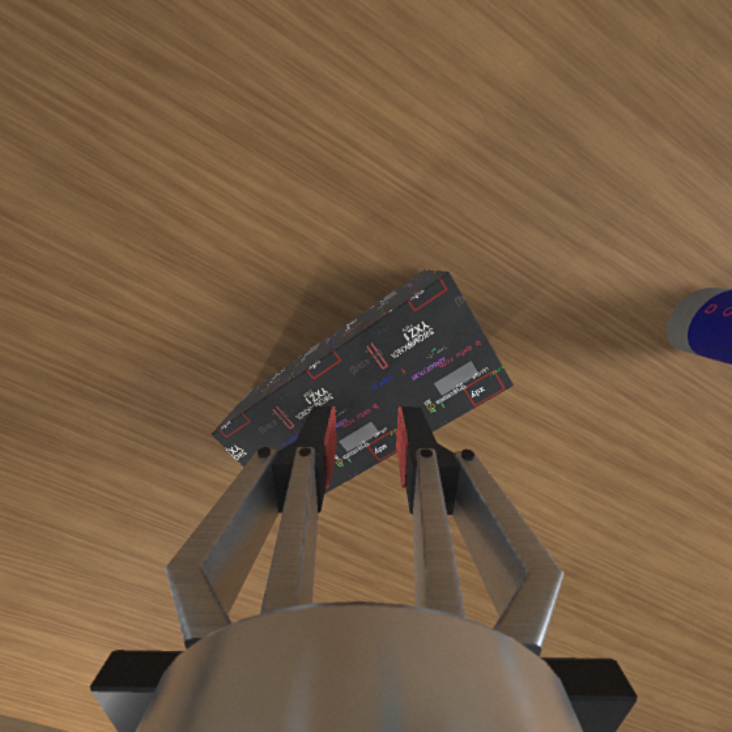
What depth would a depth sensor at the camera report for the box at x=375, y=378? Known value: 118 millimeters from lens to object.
118 millimeters

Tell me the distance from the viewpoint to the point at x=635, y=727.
288 millimeters

